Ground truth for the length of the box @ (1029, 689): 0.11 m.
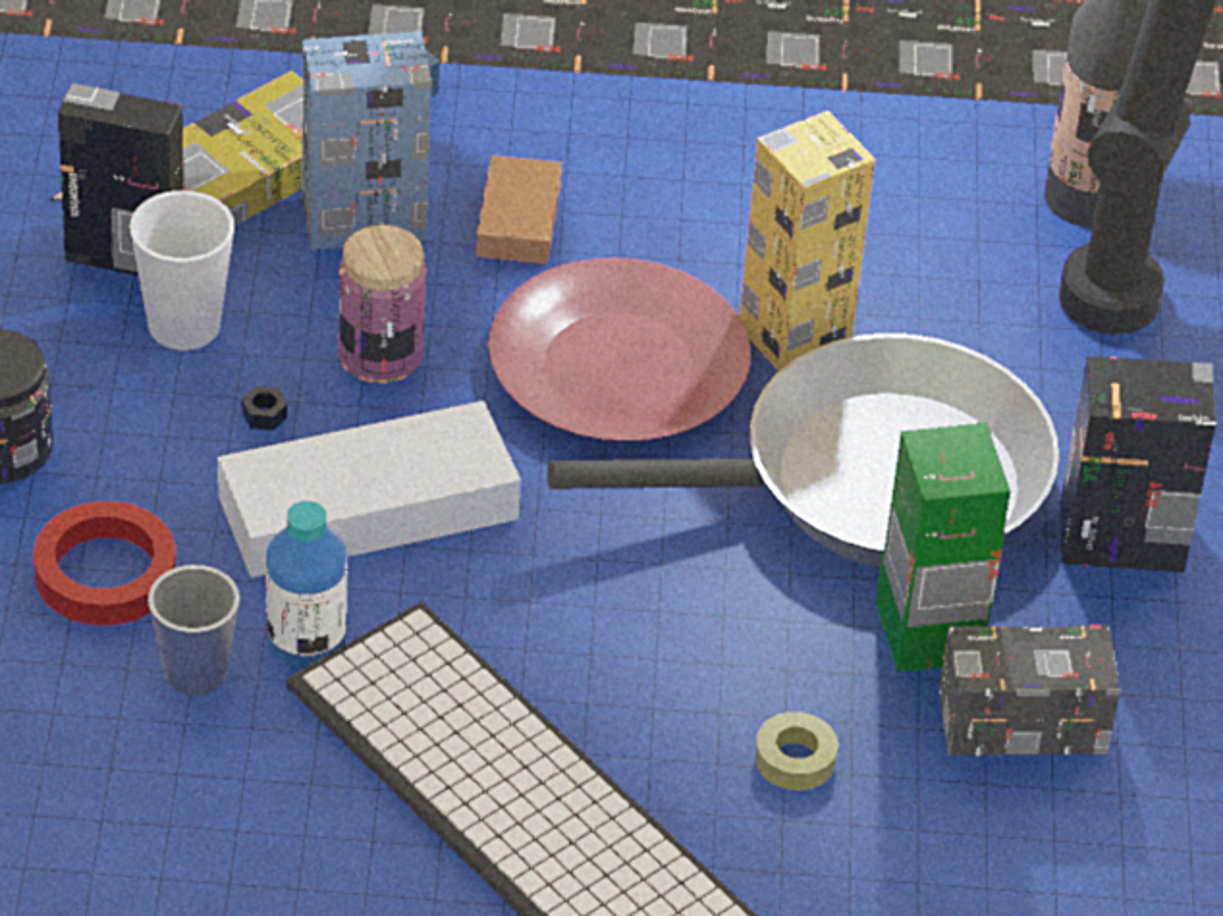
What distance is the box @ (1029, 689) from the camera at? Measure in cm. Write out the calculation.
True size ≈ 11.0 cm (as stated)
Endpoints: (940, 690), (1119, 690)
Size in pixels = 1119 − 940 = 179 px
Focal length ≈ 4370 px
Depth = focal length × true size / size in pixels = 4370 × 11.0 / 179 = 268.5 cm
